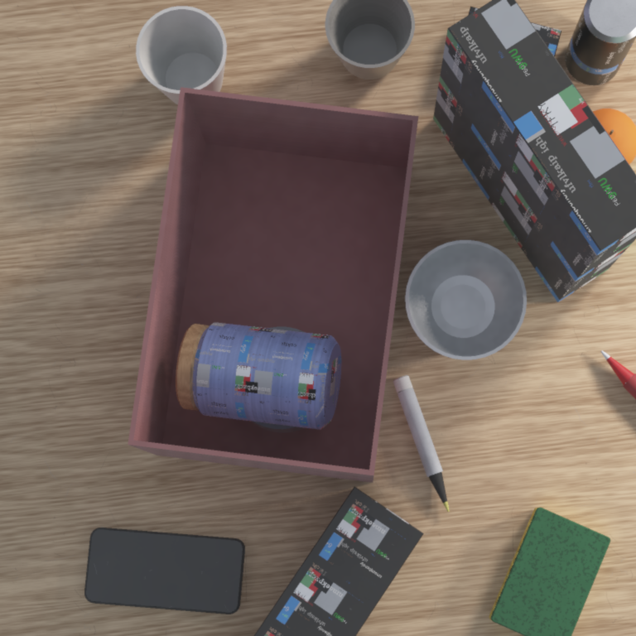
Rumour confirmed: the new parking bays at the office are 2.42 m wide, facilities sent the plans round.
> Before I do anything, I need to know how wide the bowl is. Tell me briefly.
I'd say 0.11 m.
